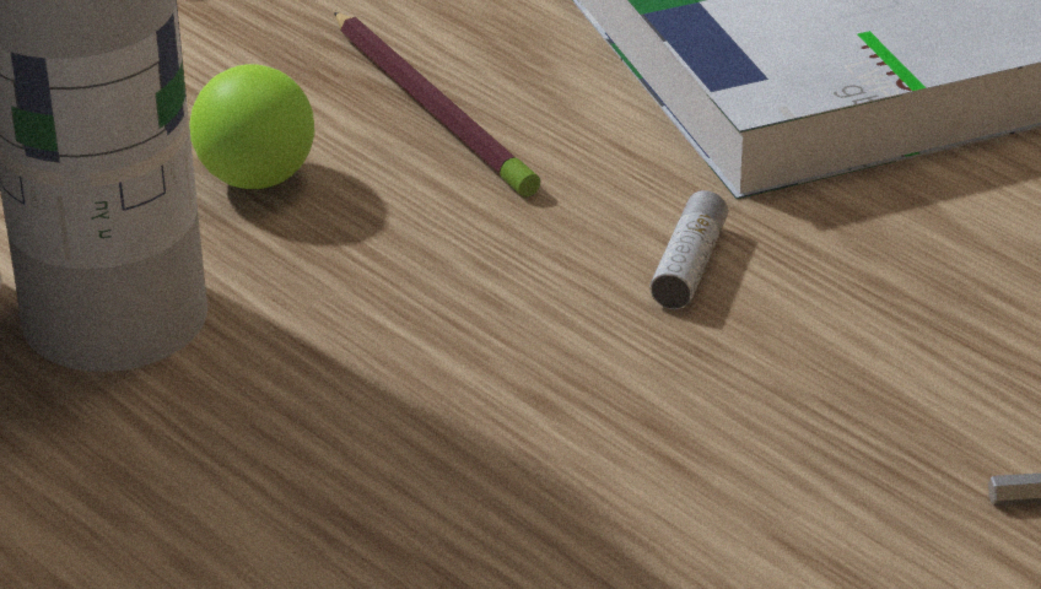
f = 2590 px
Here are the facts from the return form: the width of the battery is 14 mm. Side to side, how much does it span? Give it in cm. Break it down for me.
Actual size = 1.4 cm (your figure)
There's nothing to calculate: the width is 1.4 cm.
